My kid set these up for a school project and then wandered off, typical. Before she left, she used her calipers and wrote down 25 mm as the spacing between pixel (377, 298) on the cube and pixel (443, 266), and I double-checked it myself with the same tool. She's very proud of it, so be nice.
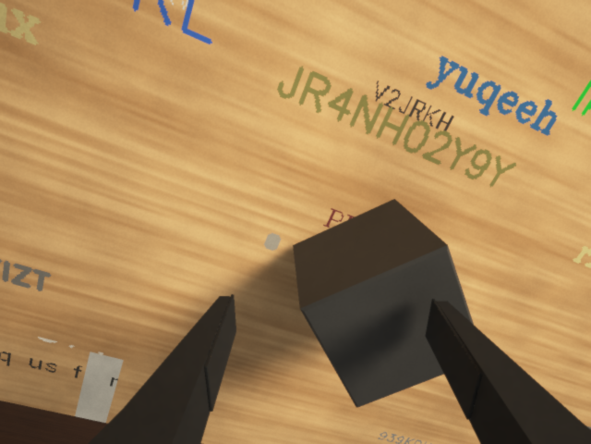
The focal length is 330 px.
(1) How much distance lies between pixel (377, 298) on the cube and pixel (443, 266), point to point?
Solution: 25 mm.
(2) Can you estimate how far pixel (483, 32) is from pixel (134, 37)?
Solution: 143 mm.
